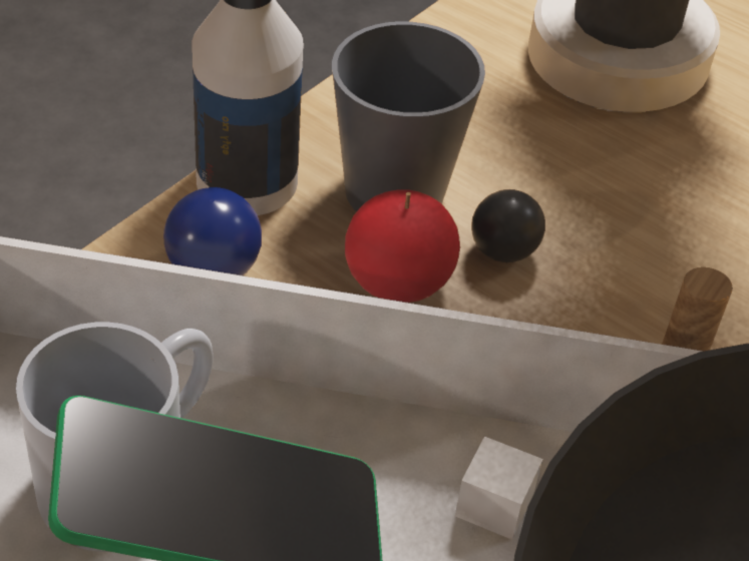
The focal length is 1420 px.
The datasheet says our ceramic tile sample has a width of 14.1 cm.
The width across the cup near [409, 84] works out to 7.7 cm.
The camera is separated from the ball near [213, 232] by 79.1 cm.
